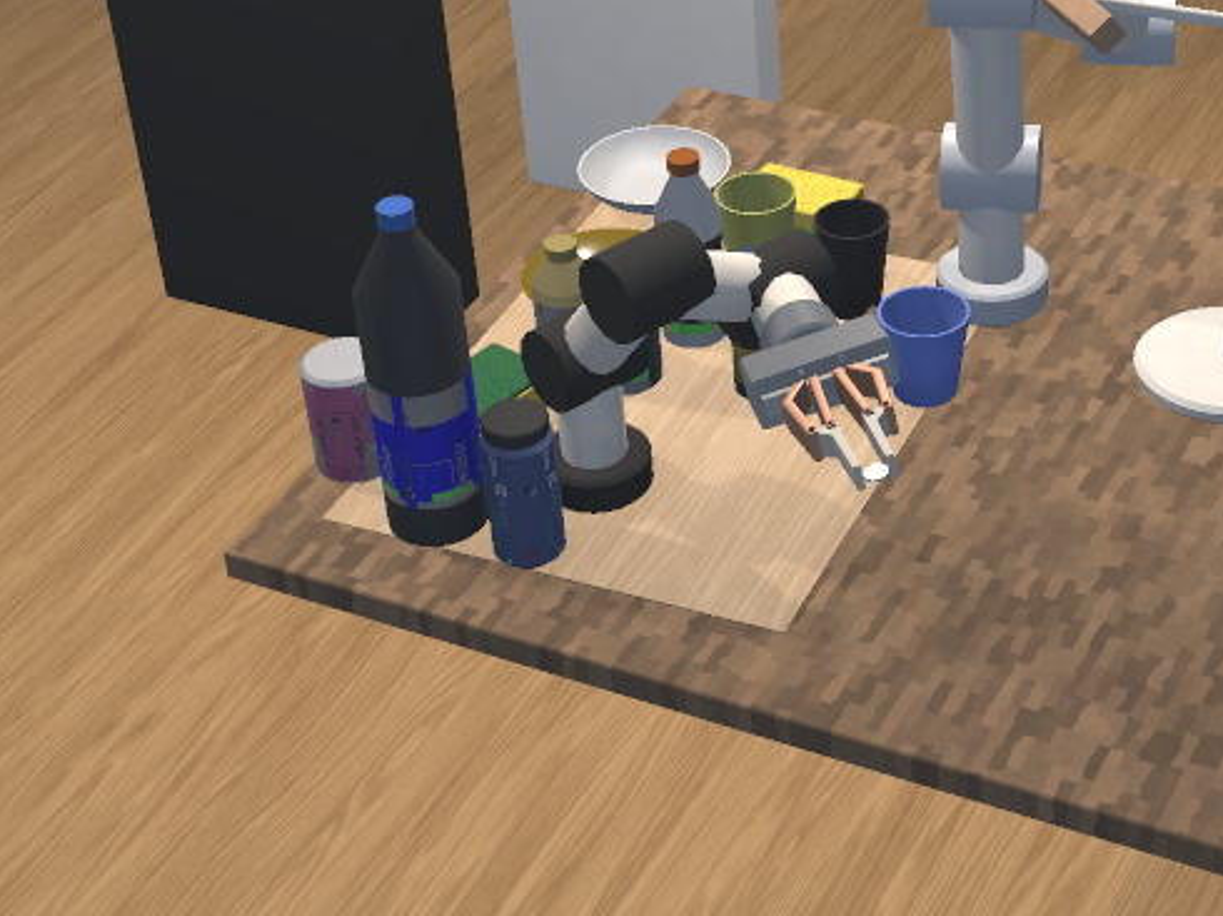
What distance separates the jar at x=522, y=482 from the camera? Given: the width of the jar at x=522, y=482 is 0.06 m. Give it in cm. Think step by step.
Physical span ≈ 6.0 cm (from the question)
Edges: (485, 487), (556, 478)
Span in pixels = √((556 - 485)² + (487 - 478)²) = 72 px
Focal length ≈ 2690 px
Depth = focal length · physical span / span in pixels = 2690 · 6.0 / 72 = 224.2 cm
